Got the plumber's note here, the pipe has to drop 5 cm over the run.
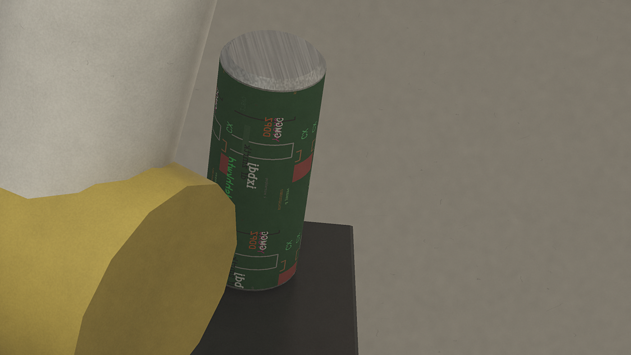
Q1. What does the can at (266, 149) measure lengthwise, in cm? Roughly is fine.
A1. The span of the can at (266, 149) along its longest direction is 14 cm.

